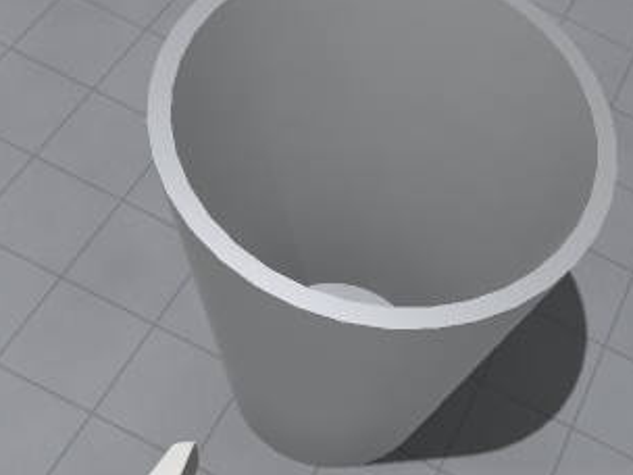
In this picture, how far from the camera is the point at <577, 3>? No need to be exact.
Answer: Approximately 28 centimeters.
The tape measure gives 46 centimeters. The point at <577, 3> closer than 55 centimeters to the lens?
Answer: yep
